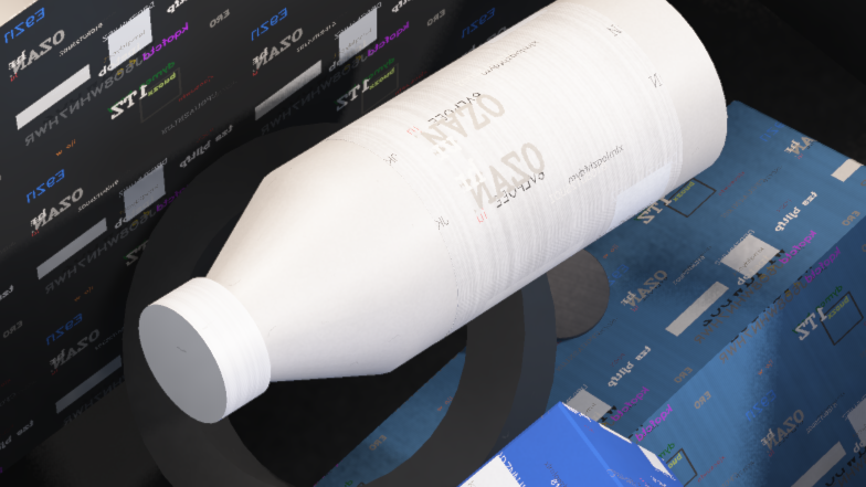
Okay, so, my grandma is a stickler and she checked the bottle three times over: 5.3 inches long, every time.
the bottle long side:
5.3 inches
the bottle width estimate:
1.8 inches
